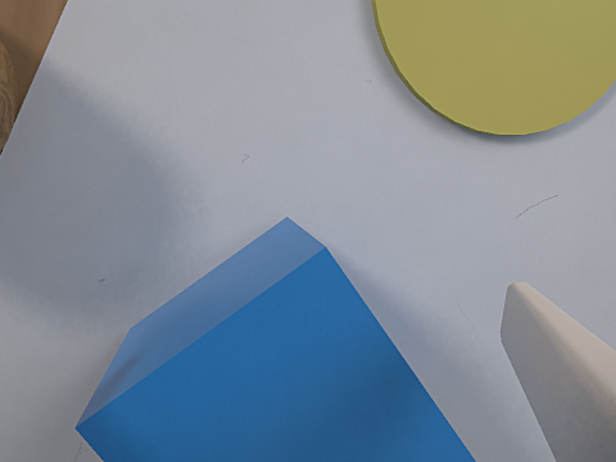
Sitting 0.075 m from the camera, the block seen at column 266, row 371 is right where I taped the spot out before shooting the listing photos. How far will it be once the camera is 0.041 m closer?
0.034 m

